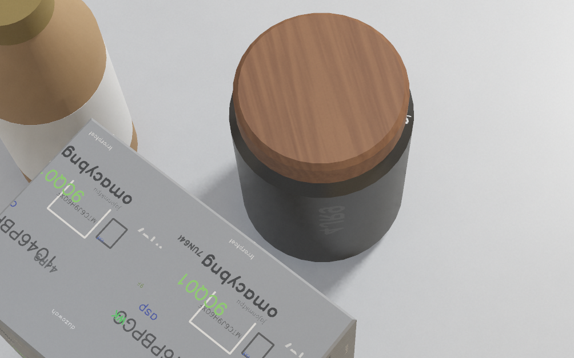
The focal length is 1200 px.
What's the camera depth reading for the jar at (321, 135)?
16.2 in
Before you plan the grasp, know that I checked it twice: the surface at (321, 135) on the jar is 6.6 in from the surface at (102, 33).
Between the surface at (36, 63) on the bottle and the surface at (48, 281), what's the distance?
4.5 in
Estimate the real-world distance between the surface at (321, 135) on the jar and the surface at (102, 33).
6.6 in
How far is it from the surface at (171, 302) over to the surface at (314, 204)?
4.7 in
